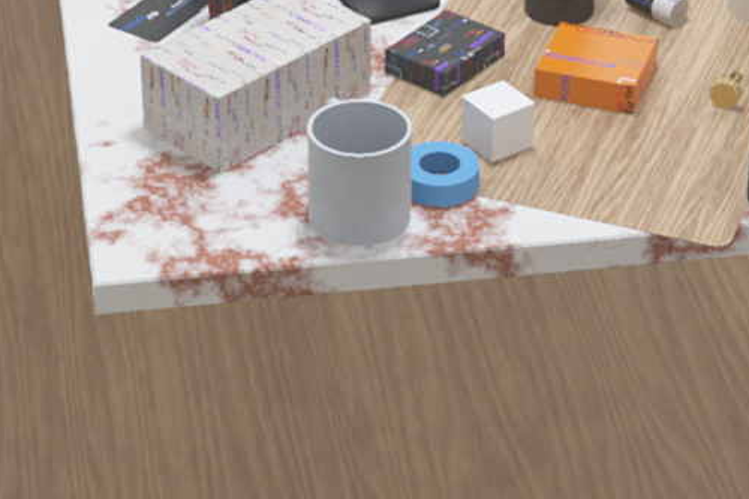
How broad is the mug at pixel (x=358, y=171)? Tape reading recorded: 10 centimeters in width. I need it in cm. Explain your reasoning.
True size = 10.0 cm (given)
Answer: 10.0 cm
